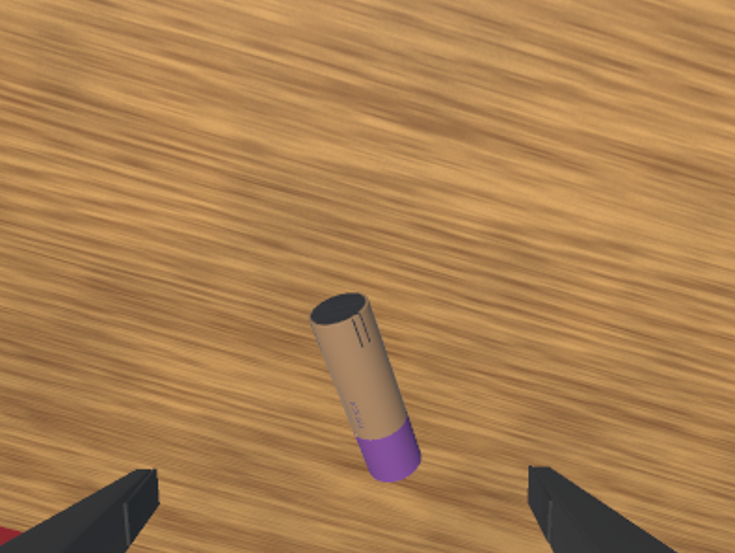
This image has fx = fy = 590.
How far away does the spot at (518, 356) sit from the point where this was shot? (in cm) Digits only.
20.7
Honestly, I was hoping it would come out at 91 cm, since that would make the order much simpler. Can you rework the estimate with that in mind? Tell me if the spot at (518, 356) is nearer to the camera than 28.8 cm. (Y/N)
Y
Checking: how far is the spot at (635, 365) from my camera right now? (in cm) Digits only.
20.3
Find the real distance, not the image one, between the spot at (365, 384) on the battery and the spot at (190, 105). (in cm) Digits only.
10.2
